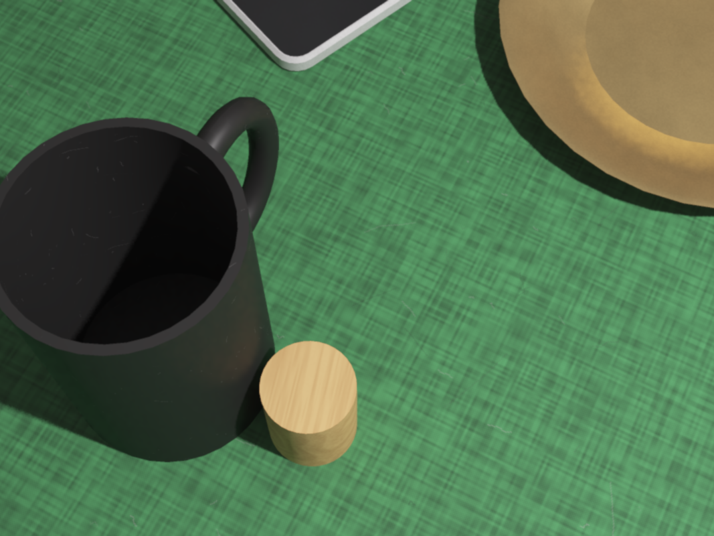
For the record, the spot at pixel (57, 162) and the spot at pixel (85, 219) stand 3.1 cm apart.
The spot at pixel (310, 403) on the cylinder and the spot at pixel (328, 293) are 5.9 cm apart.
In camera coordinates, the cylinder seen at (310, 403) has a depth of 30.1 cm.
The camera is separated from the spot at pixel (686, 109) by 37.8 cm.
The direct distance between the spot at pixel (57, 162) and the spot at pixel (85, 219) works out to 3.1 cm.
